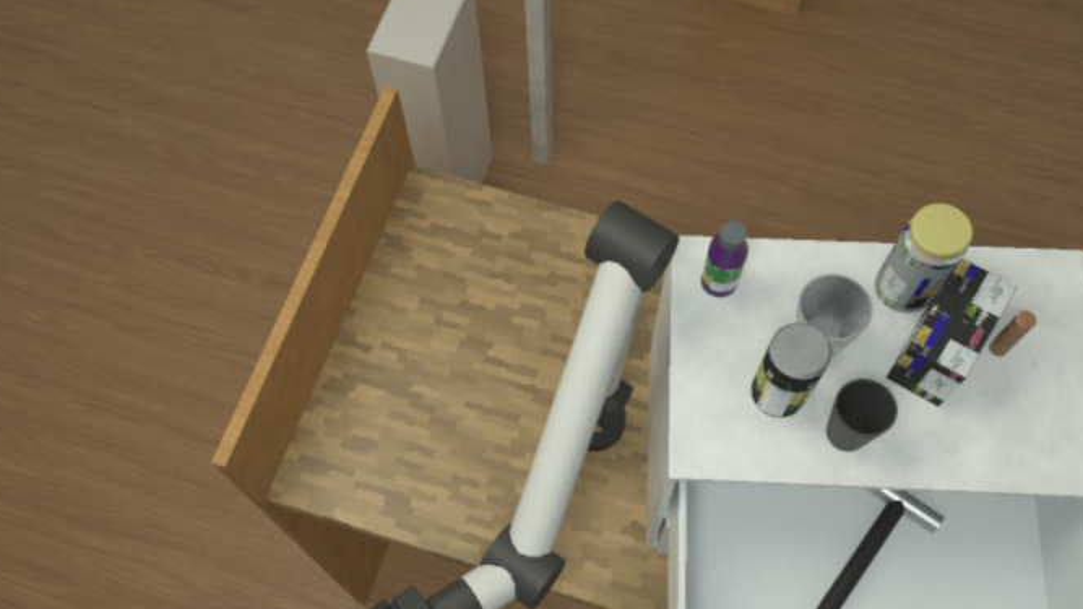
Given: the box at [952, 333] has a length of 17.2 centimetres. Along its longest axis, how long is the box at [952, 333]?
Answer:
17.2 centimetres
